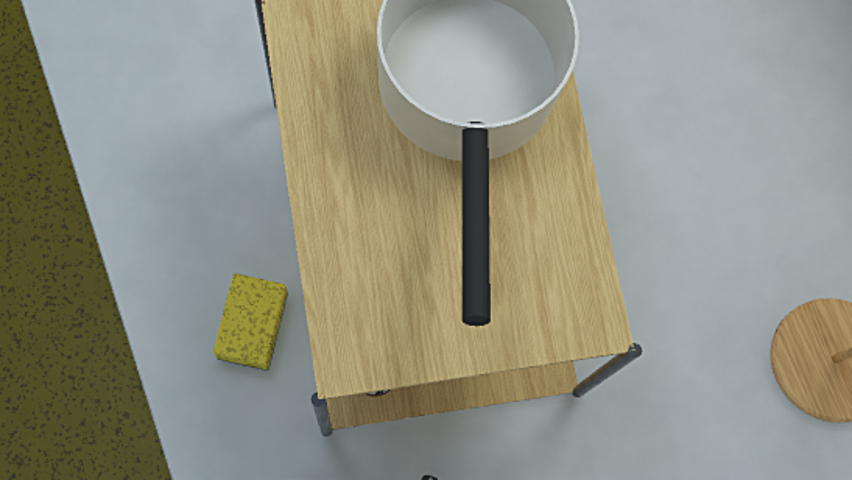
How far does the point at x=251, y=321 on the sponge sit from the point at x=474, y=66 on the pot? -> It's about 14.9in.
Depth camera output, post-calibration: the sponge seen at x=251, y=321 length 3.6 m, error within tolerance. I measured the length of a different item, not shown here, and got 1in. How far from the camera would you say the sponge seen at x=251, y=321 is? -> Looks like 49.4in.
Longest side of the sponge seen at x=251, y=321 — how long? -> Roughly 3.6in. The 3.6 m figure must have the wrong number or unit.
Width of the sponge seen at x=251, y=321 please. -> 2.4in wide.
